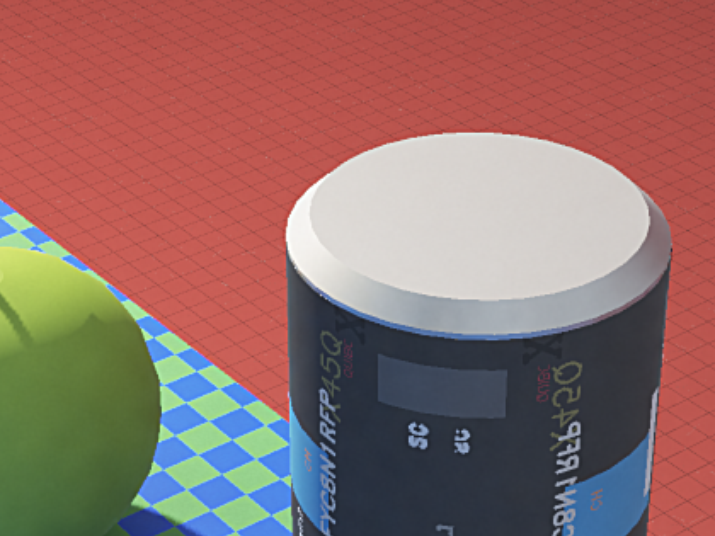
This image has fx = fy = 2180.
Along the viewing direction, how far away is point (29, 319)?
~0.451 m.
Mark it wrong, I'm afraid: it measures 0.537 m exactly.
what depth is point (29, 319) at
0.537 m.
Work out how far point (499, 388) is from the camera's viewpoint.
~0.422 m.
